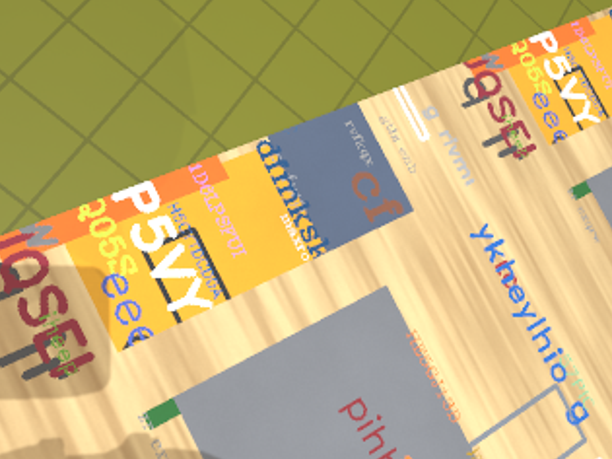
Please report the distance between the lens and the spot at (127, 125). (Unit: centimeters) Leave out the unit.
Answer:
18.8
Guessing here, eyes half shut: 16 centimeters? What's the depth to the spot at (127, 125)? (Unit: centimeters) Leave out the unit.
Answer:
18.8
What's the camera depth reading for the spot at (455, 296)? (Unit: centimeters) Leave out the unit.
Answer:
22.2
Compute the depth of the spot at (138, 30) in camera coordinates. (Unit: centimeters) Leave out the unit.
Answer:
20
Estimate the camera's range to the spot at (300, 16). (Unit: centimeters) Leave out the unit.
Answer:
23
